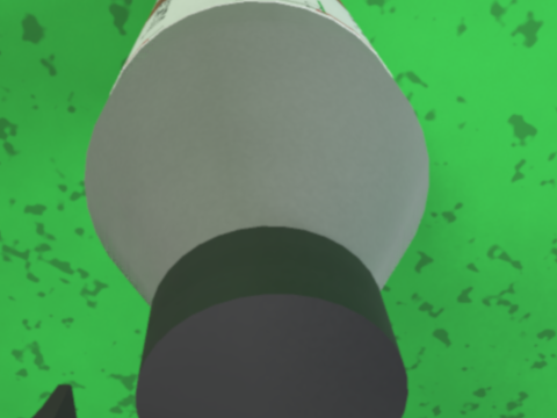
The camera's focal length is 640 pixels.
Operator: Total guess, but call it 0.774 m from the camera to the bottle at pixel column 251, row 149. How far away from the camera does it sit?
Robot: Depth: 0.084 m.
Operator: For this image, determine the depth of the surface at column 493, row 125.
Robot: Estimated at 0.228 m.
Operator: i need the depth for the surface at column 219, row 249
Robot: It's 0.072 m away.
